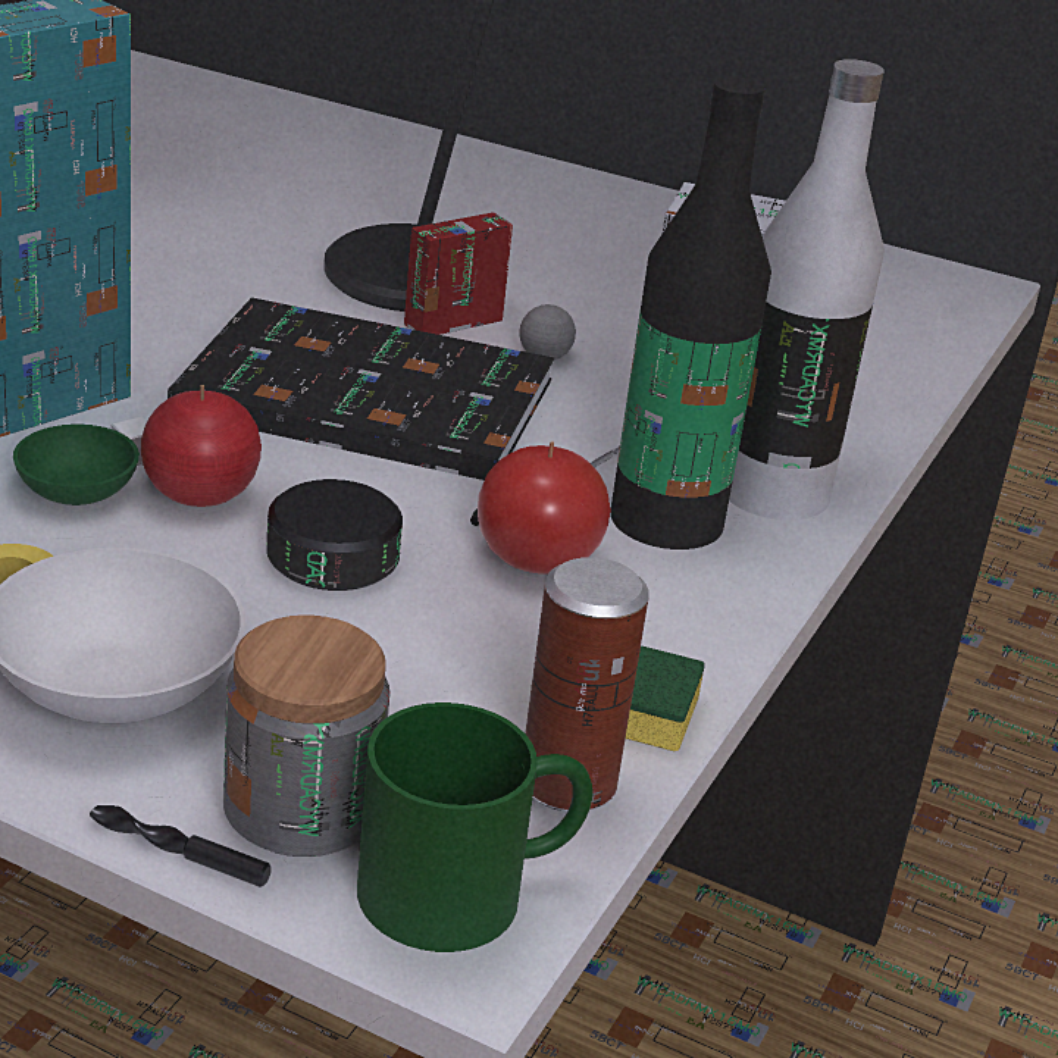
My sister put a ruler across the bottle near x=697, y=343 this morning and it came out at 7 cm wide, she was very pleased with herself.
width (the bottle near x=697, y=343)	7 cm
